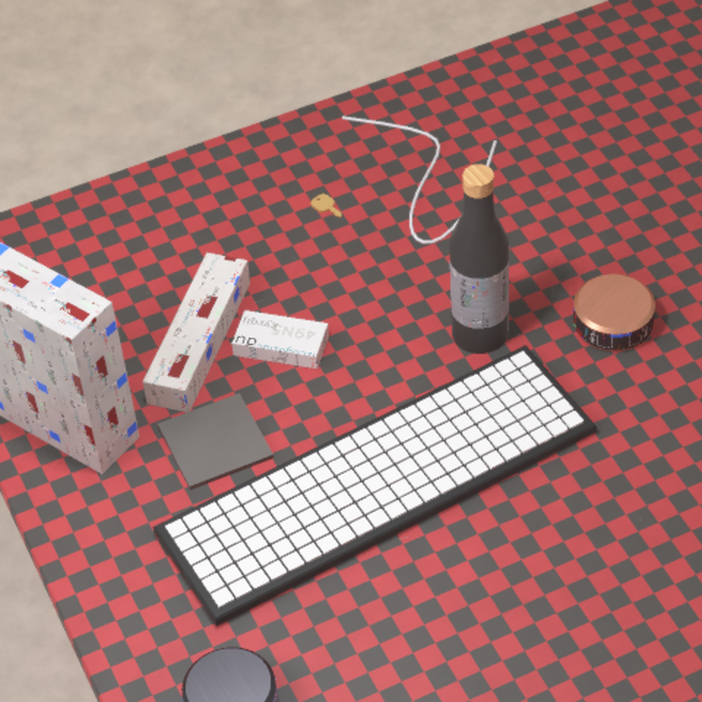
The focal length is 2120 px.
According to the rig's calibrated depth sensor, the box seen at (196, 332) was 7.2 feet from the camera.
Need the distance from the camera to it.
7.2 feet.

